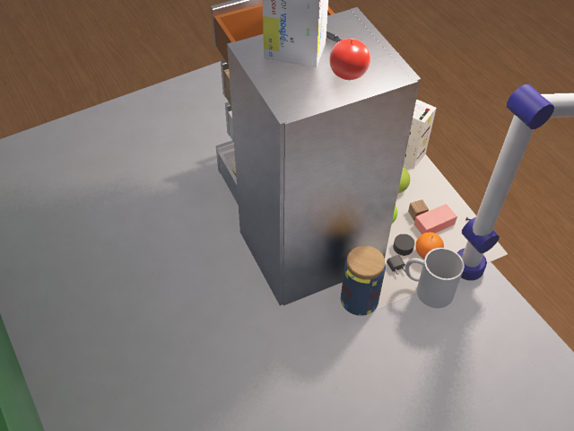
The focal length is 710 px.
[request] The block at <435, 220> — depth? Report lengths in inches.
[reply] about 65.6in
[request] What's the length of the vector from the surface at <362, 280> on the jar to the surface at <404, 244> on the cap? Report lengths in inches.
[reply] about 9.4in
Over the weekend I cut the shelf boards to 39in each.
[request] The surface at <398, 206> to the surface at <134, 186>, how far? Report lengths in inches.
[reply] about 25.7in
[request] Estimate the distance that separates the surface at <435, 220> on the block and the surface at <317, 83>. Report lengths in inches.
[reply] about 23.9in
